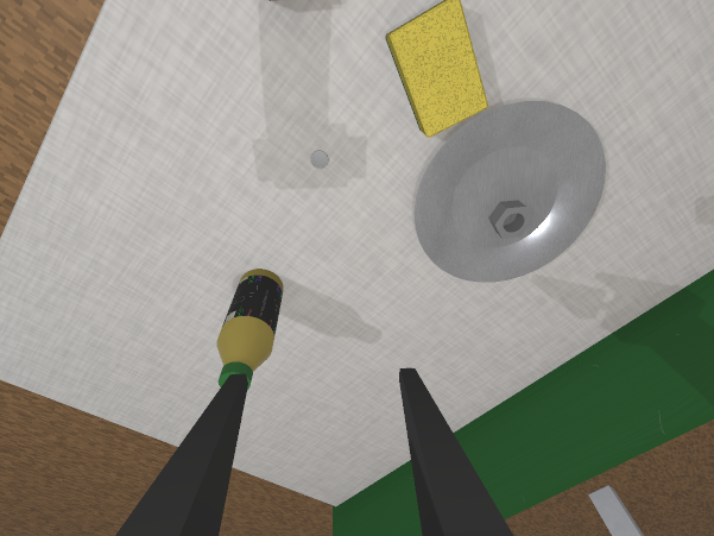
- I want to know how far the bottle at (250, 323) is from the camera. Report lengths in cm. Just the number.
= 36.7
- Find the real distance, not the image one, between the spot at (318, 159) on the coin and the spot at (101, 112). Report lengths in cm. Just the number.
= 21.9
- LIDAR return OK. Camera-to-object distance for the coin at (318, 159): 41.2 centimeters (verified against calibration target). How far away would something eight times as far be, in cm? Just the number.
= 329.6
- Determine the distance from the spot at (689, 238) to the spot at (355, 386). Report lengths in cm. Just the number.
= 54.2
